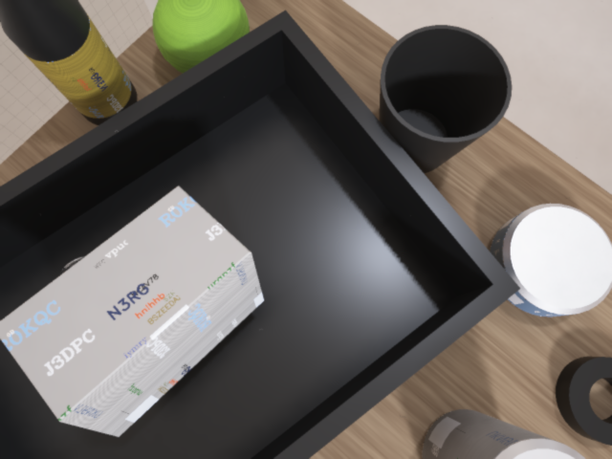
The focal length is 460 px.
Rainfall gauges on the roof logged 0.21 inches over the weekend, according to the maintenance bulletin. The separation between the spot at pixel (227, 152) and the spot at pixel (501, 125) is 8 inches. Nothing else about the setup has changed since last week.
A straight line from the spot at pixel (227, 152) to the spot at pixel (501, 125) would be 8 inches long.
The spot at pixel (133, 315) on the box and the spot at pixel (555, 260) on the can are 10 inches apart.
